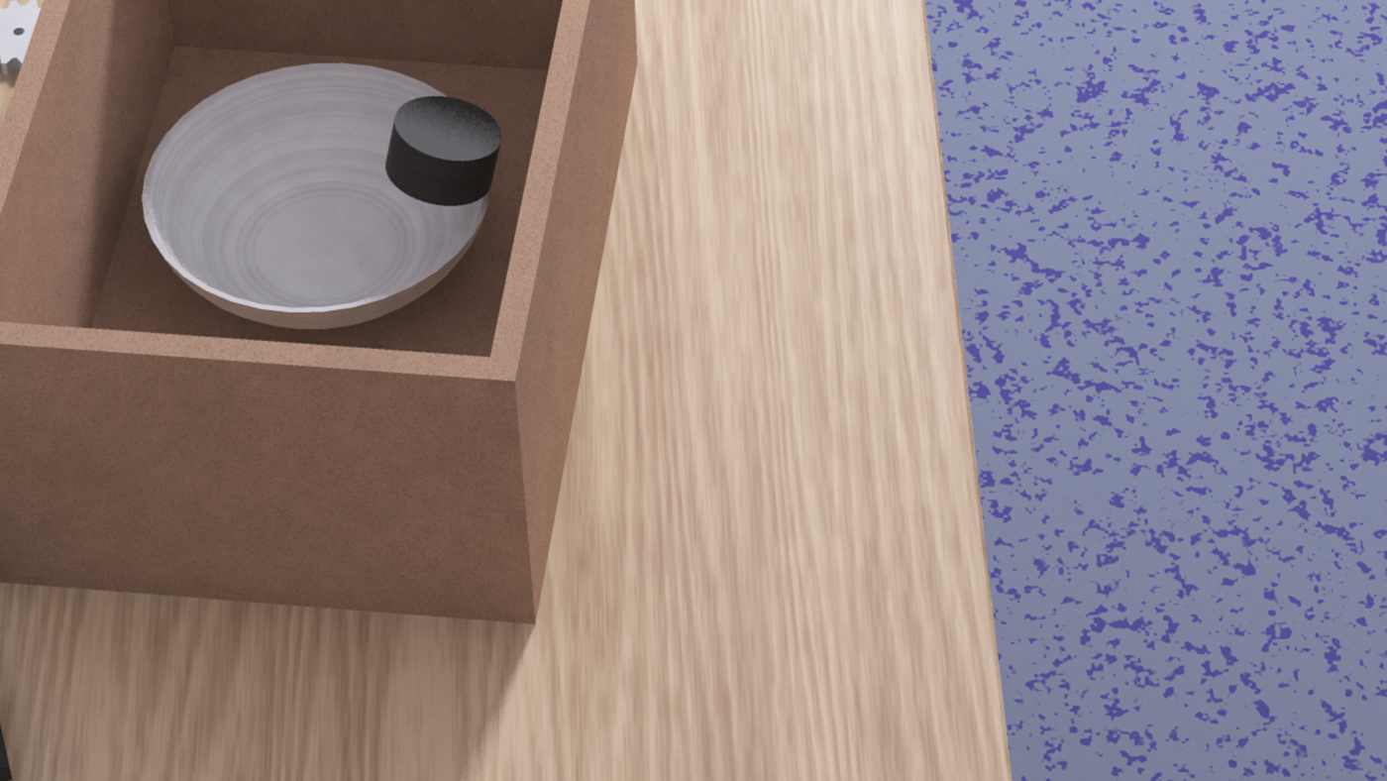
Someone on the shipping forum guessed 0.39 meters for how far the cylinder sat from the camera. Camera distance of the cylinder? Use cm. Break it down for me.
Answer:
True span ≈ 5.3 cm
Opposite edges: (390, 139), (496, 162)
Span in pixels = √((496 - 390)² + (162 - 139)²) = 108 px
Focal length ≈ 3910 px
Distance from the camera = focal length · true span / span in pixels = 3910 · 5.3 / 108 = 191.9 cm
